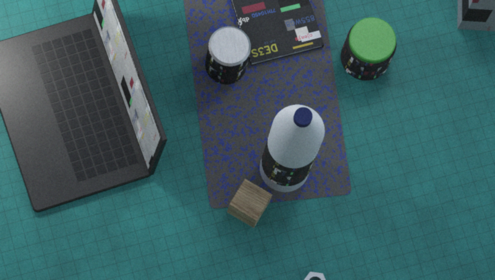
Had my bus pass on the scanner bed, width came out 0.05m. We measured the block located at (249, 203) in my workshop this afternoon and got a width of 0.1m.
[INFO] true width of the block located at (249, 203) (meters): 0.1
